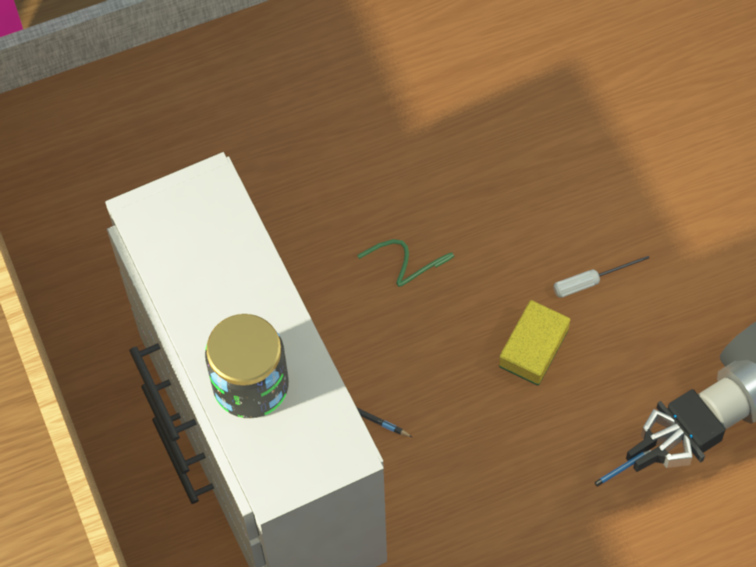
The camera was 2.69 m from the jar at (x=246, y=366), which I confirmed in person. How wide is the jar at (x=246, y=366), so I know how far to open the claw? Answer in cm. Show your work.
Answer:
Distance = 269.0 cm (as stated)
Opposite edges: (208, 372), (285, 359)
Size in the image = sqrt((285 - 208)^2 + (372 - 359)^2) = 78 px
Focal length ≈ 2090 px
Real size = distance * size in the image / focal length = 269.0 * 78 / 2090 = 10.0 cm
